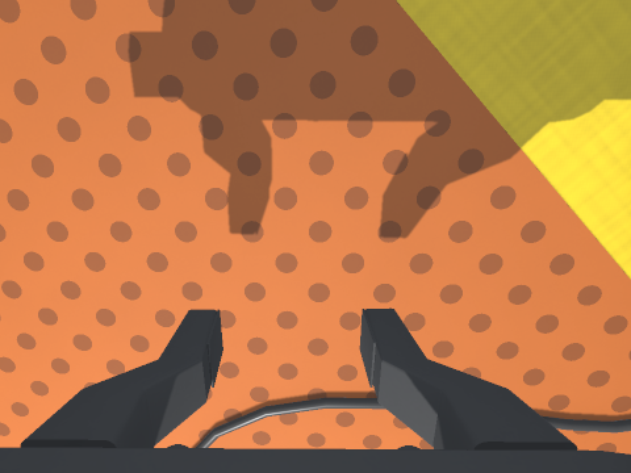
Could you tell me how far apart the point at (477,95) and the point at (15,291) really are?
17.3cm
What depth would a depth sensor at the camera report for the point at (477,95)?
11.8cm
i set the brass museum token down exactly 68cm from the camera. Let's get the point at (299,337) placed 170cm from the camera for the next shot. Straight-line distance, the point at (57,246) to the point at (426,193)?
12.9cm
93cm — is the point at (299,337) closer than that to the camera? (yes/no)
Yes
